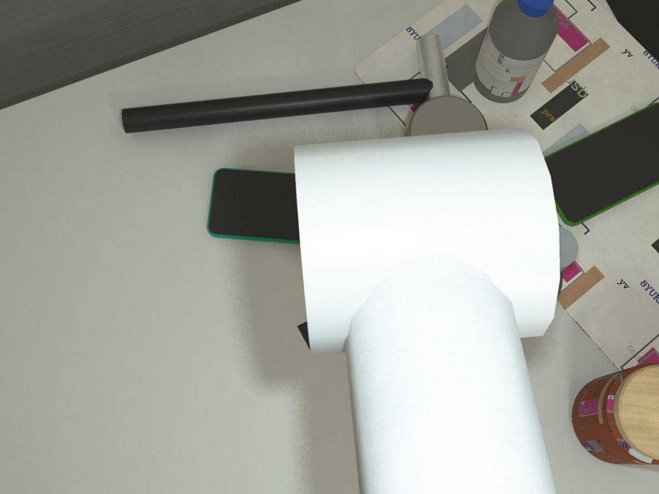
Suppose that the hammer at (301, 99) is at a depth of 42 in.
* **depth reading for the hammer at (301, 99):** 42 in
